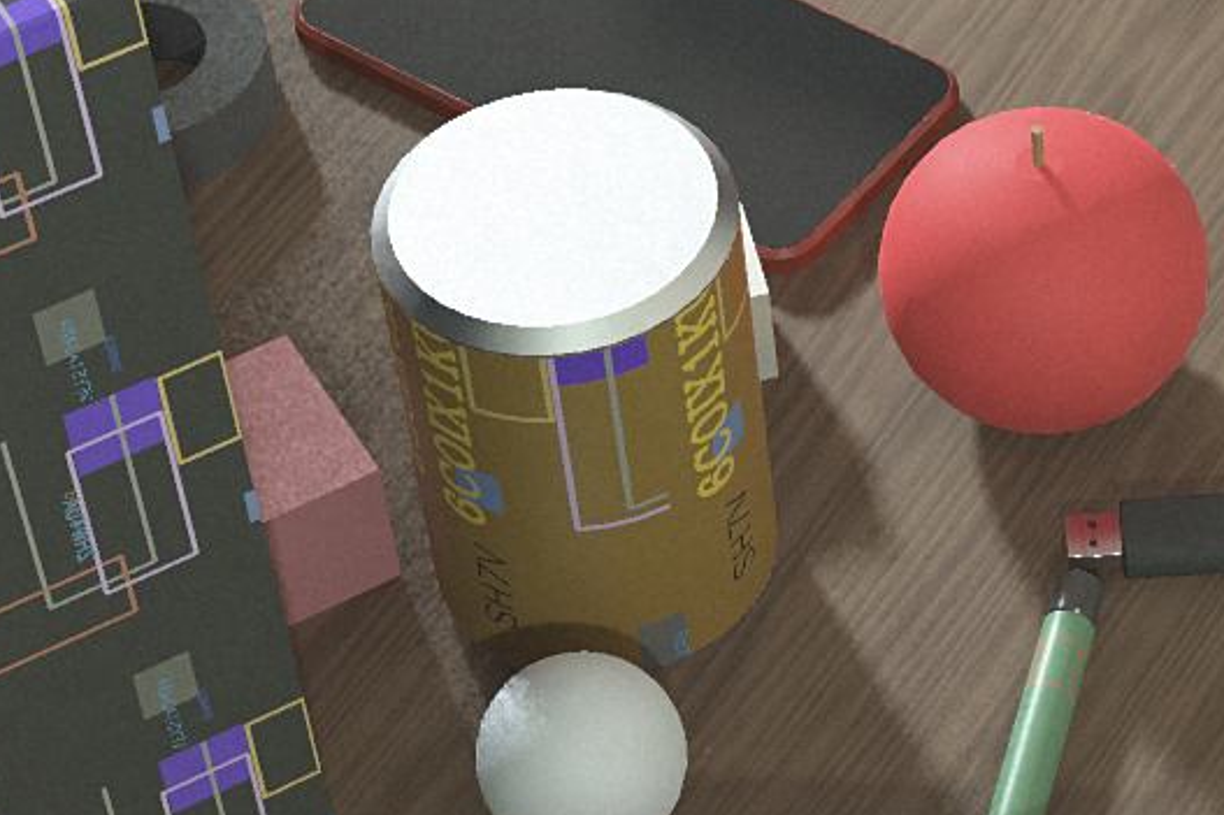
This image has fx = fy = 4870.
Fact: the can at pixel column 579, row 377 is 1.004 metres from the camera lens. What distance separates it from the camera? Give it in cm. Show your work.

Depth = 100.4 cm (as stated)
Answer: 100.4 cm
